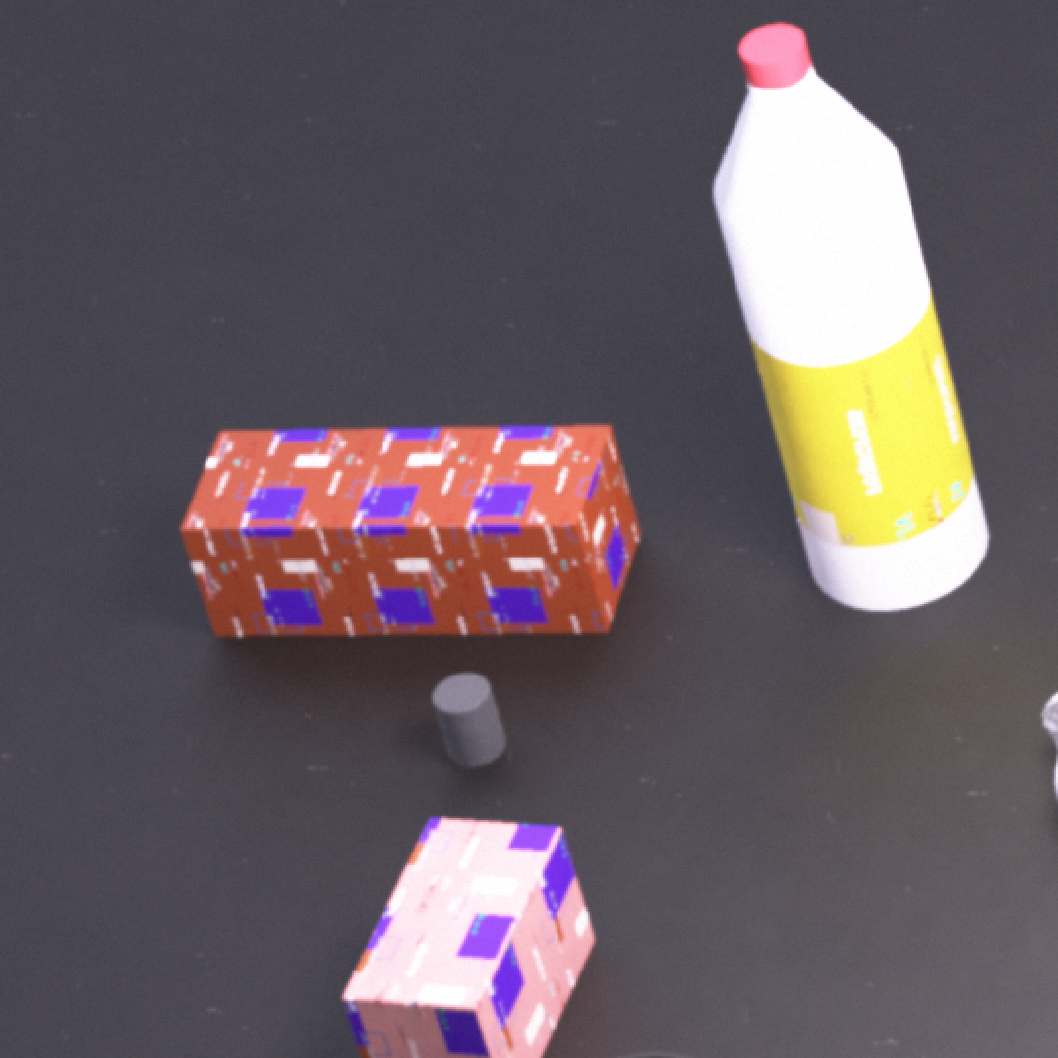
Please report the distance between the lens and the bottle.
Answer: 3.65 m
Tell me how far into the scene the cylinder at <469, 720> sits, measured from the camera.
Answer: 3.7 m
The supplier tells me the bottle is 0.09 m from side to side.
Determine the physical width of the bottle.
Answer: 0.09 m
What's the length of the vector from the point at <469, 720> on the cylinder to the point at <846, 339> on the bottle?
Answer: 0.27 m
